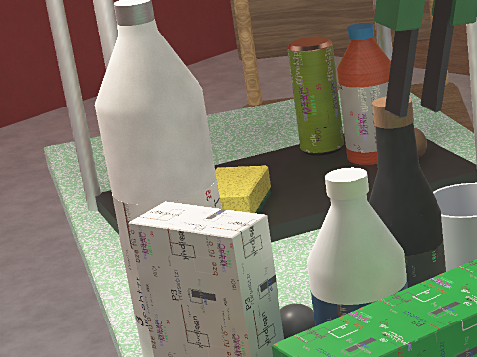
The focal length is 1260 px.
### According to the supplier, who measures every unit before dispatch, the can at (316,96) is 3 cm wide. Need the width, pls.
3 cm

